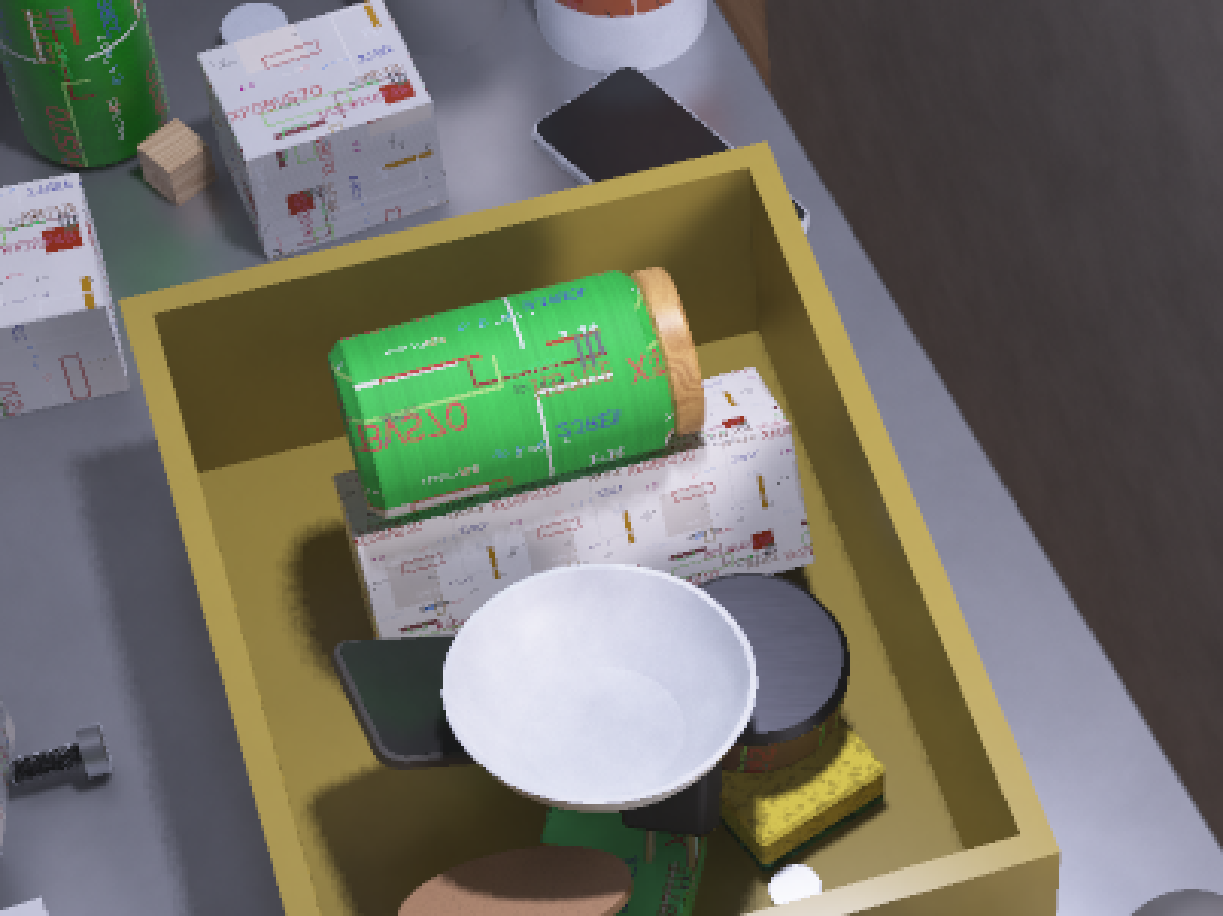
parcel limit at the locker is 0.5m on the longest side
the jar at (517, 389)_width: 0.08m
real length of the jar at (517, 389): 0.15m
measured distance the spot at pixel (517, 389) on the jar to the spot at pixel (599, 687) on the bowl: 0.13m
